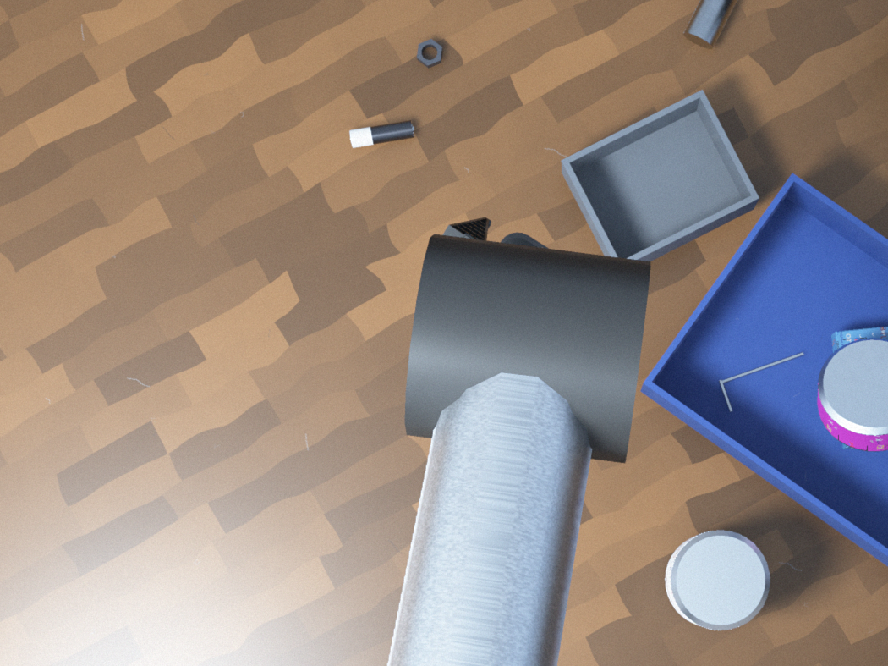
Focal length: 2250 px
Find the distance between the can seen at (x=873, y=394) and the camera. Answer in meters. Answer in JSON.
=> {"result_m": 1.71}
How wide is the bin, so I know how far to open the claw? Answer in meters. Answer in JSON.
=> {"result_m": 0.13}
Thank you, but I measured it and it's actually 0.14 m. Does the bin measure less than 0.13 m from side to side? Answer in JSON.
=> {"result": false}
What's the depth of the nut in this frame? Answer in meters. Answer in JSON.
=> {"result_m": 1.97}
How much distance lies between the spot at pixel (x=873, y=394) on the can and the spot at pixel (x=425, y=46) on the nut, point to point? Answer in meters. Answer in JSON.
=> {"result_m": 0.5}
